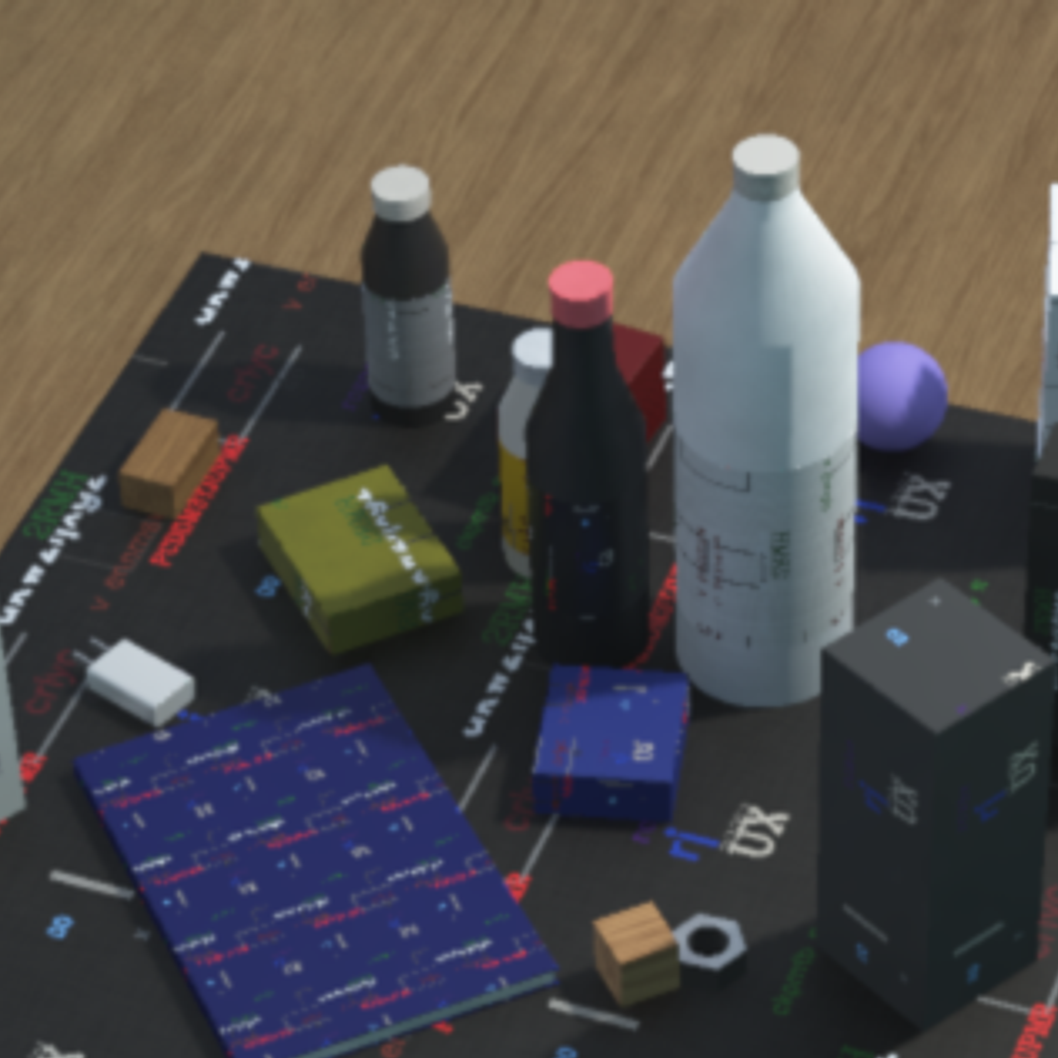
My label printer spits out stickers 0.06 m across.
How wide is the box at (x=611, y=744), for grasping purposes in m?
0.07 m
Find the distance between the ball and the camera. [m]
2.51 m
